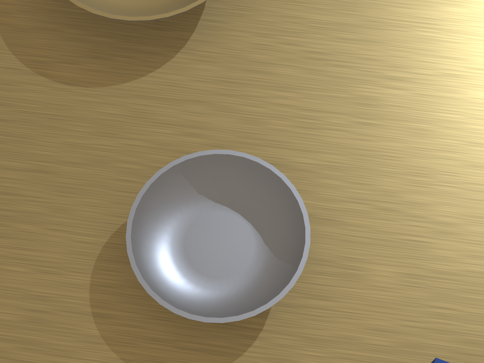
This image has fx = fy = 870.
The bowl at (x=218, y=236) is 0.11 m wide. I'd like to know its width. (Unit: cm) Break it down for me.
Actual size = 11.0 cm (given)
Answer: 11.0 cm
